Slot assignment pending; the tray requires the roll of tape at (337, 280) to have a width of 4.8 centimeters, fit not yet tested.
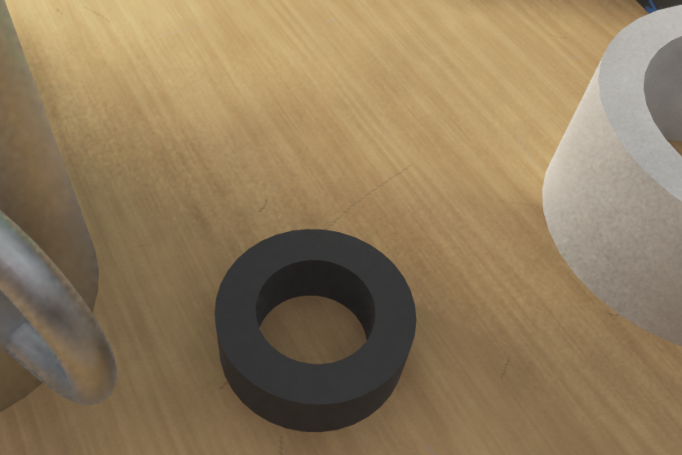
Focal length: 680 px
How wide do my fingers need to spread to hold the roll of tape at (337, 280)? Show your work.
Distance from the camera ≈ 17.9 cm
Opposite edges: (218, 342), (415, 317)
Size in pixels = √((415 - 218)² + (342 - 317)²) = 199 px
Actual size = distance from the camera × size in pixels / focal length = 17.9 × 199 / 680 = 5.2 cm
